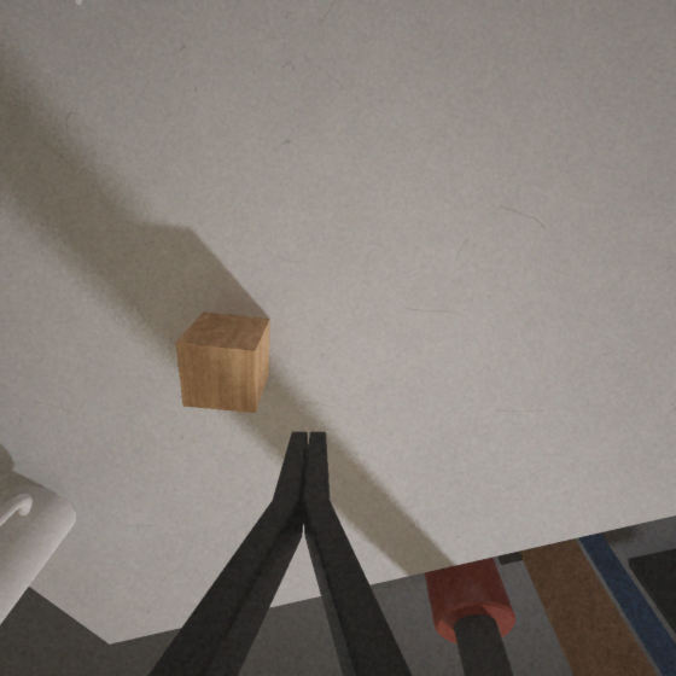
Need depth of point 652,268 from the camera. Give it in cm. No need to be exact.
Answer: 24cm
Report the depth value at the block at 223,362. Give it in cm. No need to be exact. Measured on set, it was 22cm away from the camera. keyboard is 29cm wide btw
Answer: 22cm
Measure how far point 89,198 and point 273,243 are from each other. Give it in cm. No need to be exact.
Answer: 12cm
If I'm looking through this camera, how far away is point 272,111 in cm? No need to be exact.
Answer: 20cm
